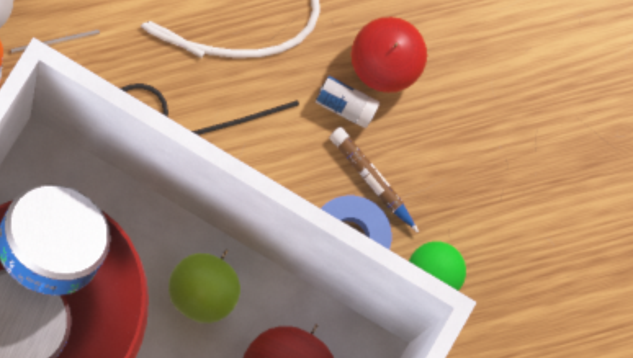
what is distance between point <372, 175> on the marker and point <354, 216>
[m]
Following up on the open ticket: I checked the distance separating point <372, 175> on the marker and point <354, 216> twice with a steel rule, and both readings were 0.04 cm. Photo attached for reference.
I think there's been a mix-up: it looks like 0.04 meters, not 0.04 cm.
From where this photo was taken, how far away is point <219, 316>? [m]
2.3 meters
